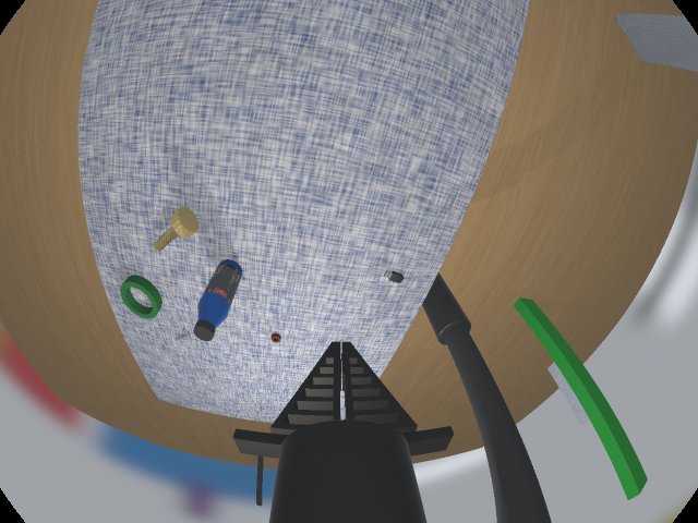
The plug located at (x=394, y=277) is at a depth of 0.472 m.
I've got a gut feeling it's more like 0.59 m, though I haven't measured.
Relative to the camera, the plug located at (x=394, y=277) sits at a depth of 0.472 m.
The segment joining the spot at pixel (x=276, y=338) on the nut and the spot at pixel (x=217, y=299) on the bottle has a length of 0.232 m.
